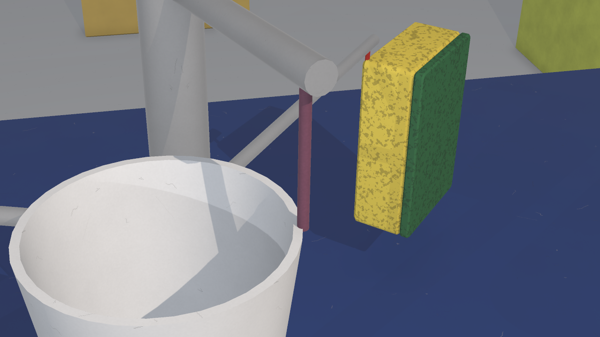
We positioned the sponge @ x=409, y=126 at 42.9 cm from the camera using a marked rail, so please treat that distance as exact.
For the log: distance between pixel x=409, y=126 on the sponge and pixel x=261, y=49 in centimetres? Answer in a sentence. It comes to 22.5 cm.
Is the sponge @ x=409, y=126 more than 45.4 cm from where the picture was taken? No
